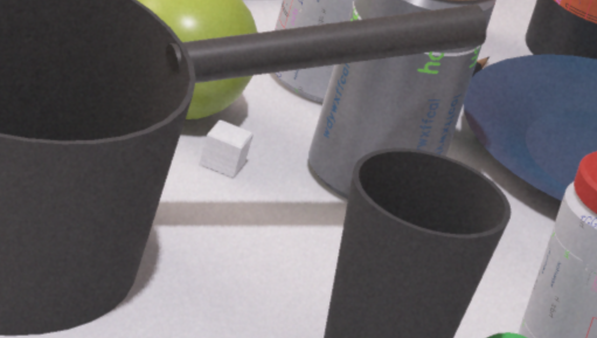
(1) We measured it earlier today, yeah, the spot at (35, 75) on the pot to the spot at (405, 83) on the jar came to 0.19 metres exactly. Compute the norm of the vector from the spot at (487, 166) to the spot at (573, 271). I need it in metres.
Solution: It comes to 0.21 metres.
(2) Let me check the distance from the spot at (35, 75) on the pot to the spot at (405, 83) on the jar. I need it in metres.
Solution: 0.19 metres, as you mentioned.
